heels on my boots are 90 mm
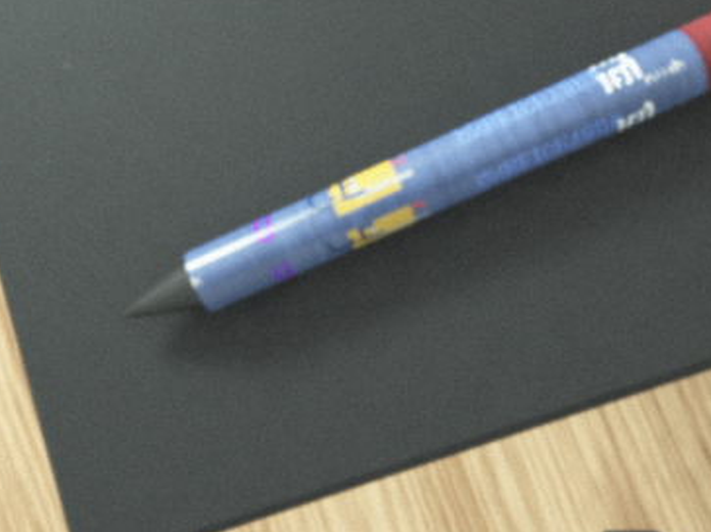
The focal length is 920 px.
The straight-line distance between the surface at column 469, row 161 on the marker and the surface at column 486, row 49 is 27 mm.
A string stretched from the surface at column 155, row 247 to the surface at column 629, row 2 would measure 99 mm.
